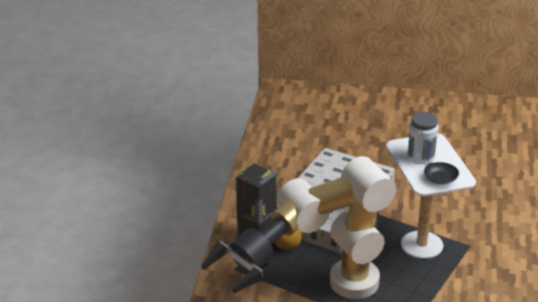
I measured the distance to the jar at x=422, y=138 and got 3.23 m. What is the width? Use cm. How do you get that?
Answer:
Distance from the camera = 323.0 cm (from the question)
Edges: (409, 137), (436, 139)
Span in the image = √((436 - 409)² + (139 - 137)²) = 27 px
Focal length ≈ 1100 px
Real span = distance from the camera · span in the image / focal length = 323.0 · 27 / 1100 = 7.9 cm
